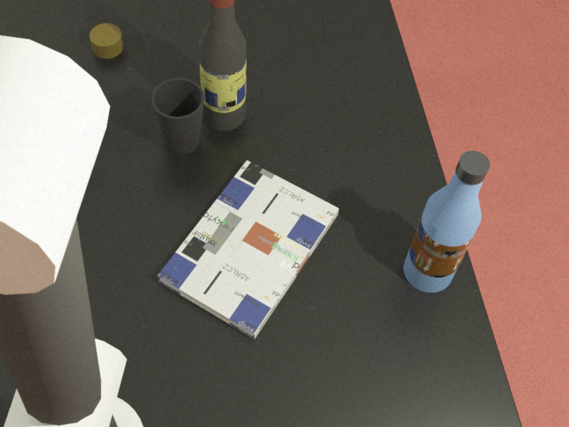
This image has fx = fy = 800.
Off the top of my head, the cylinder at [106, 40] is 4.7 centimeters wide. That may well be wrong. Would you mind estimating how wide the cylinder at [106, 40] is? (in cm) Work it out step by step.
Depth ≈ 116.0 cm
Endpoints: (91, 43), (121, 38)
Apparent span = √((121 − 91)² + (43 − 38)²) = 30 px
Physical span = depth × apparent span ÷ focal length = 116.0 × 30 ÷ 800 = 4.3 cm
